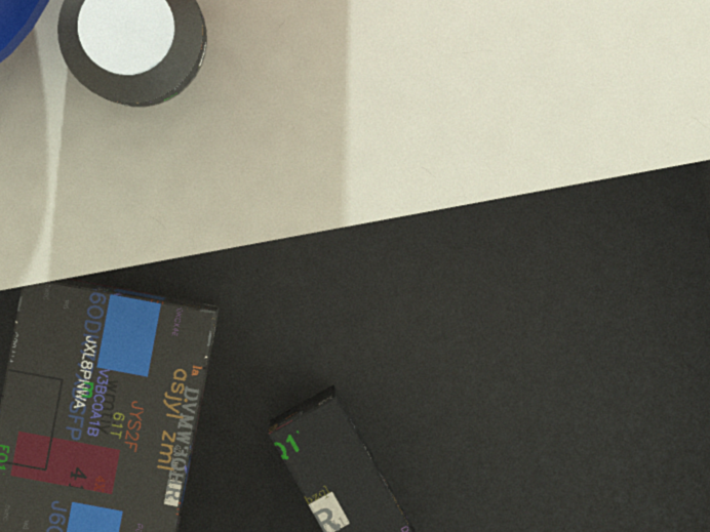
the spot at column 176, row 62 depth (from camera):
1.24m
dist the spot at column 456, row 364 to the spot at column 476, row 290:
0.03m
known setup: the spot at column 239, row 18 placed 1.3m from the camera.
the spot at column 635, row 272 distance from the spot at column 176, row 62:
0.28m
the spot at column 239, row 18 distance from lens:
1.3m
